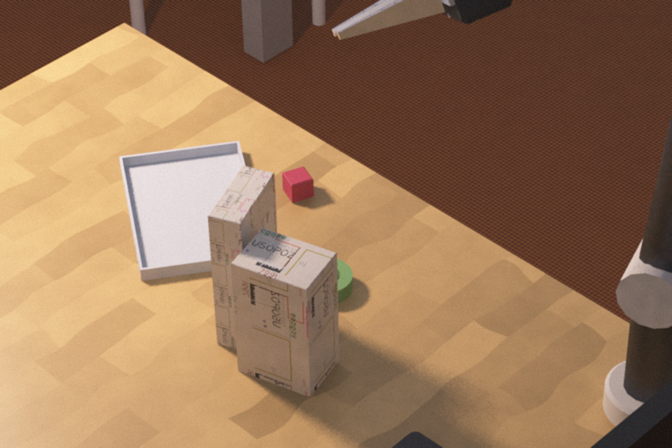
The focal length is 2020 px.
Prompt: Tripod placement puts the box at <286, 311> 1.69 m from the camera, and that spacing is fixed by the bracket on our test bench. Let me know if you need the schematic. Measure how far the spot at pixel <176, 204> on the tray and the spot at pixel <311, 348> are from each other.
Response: 0.3 m

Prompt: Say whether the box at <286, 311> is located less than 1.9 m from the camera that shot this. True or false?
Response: True

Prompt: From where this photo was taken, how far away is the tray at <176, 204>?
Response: 1.94 m

